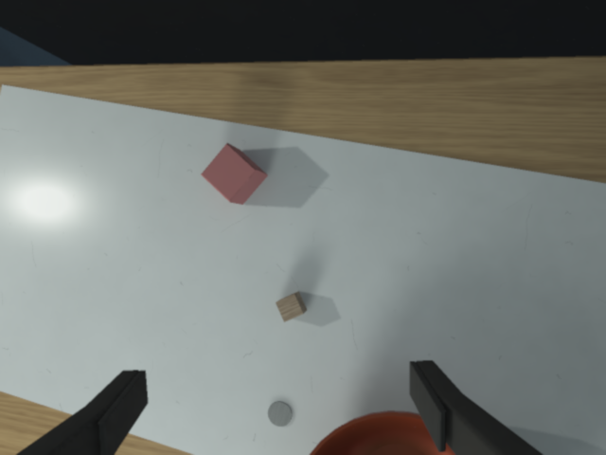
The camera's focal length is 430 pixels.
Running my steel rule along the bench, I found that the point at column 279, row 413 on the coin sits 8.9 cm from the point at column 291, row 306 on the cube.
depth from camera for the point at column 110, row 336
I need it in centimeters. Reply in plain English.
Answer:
Measured from the camera, the point at column 110, row 336 is 36.8 cm away.
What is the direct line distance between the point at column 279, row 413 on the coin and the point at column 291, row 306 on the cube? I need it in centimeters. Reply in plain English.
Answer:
A string stretched from the point at column 279, row 413 on the coin to the point at column 291, row 306 on the cube would measure 8.9 cm.
